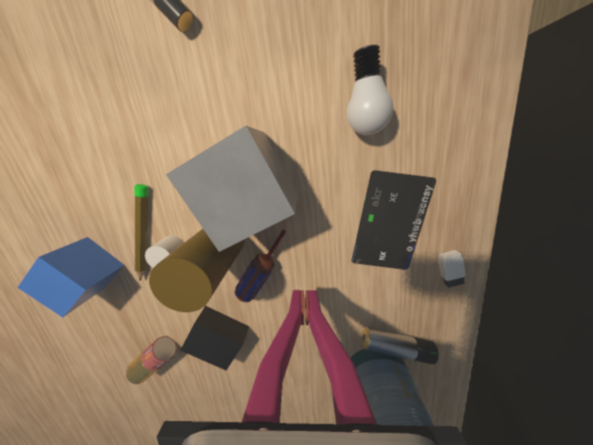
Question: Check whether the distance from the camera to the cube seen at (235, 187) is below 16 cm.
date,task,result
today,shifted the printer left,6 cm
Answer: Yep

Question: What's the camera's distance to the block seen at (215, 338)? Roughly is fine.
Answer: 21 cm

